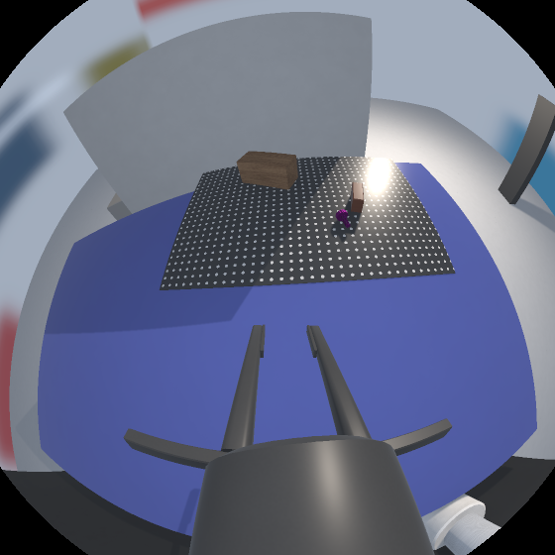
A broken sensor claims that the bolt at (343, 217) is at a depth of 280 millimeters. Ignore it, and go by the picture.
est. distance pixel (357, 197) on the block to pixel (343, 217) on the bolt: 41 millimeters
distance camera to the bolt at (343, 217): 290 millimeters
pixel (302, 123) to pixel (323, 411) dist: 762 millimeters
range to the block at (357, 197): 288 millimeters
